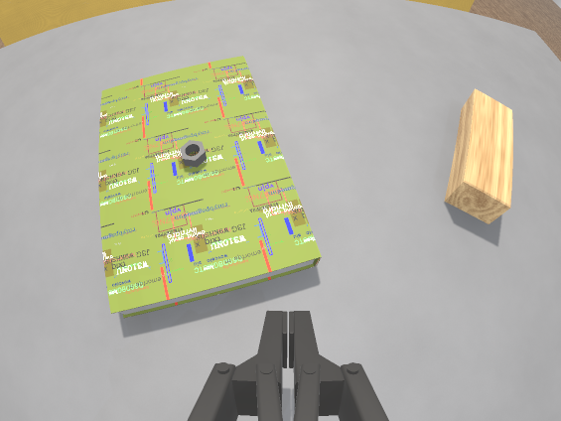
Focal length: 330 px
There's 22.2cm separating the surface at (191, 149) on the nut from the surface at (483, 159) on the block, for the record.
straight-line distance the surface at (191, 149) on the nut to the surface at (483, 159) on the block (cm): 22.2
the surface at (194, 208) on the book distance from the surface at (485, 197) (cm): 20.8
